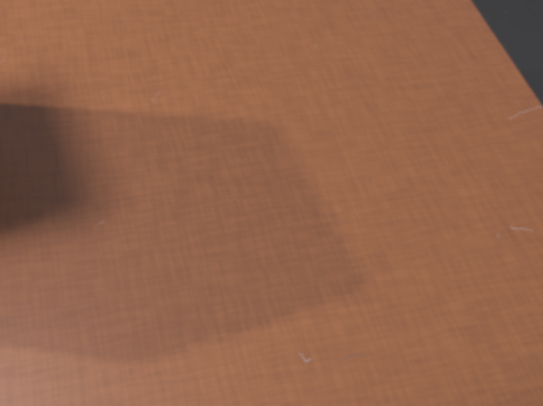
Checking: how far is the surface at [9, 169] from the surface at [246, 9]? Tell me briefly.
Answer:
Just about 6 inches.
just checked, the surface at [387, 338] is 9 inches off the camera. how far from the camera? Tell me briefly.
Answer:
9 inches from the camera.
